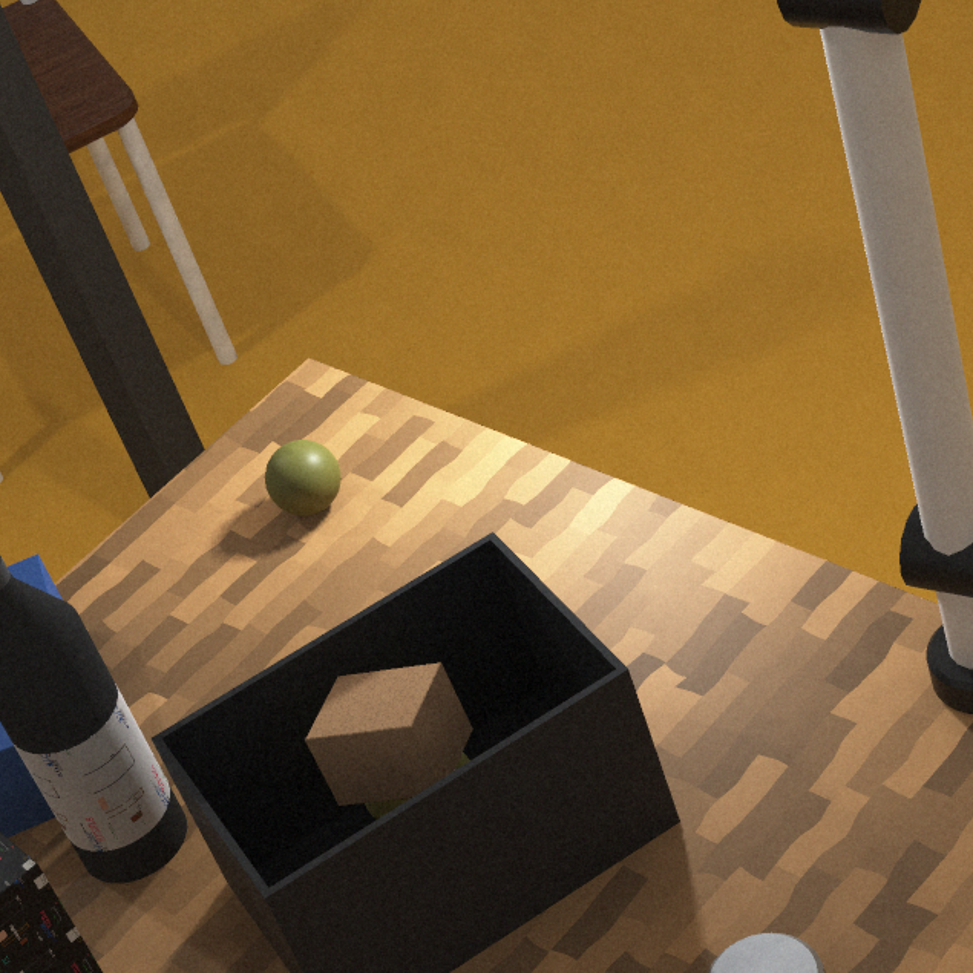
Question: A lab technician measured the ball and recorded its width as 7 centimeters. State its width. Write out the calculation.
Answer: Real span = 7.0 cm (your figure)
There's nothing to calculate: the width is 7.0 cm.
